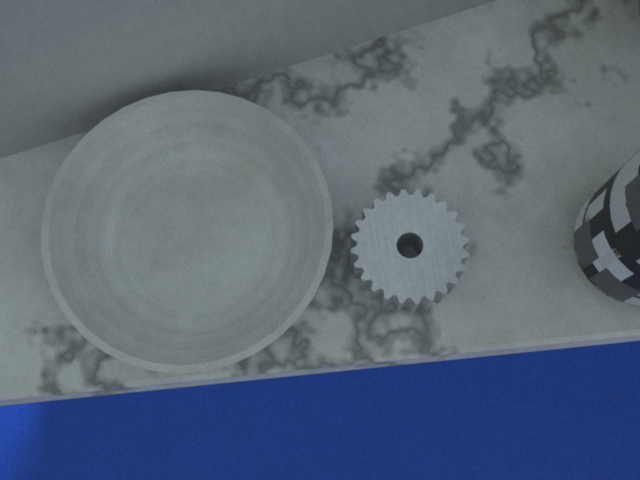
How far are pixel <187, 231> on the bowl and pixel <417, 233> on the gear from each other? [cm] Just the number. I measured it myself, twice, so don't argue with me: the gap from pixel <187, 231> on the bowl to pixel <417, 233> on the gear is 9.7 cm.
9.7

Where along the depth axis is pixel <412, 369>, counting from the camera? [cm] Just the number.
118.1

